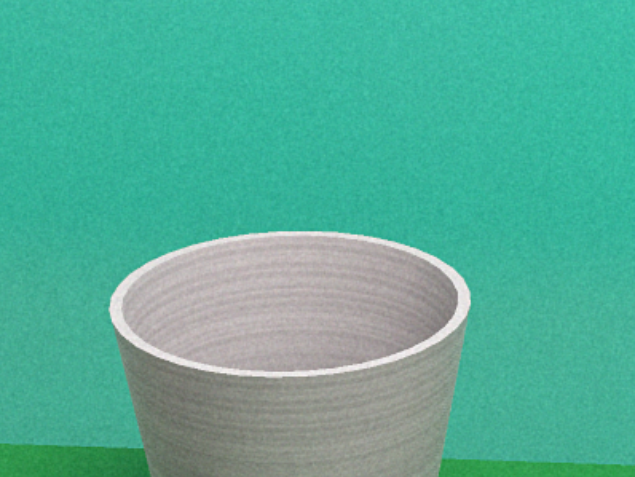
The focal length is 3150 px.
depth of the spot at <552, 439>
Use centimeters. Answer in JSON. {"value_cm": 97.5}
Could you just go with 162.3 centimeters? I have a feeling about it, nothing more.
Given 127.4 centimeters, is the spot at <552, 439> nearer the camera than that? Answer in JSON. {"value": true}
